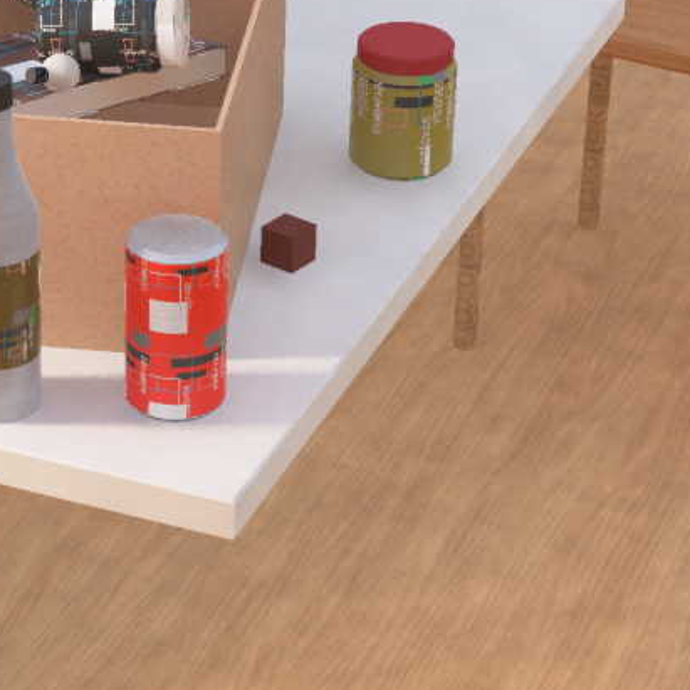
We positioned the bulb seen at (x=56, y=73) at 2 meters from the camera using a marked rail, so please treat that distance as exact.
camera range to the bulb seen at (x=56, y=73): 2 meters
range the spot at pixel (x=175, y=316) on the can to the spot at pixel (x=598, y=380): 1.71 meters
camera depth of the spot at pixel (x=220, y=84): 2.27 meters
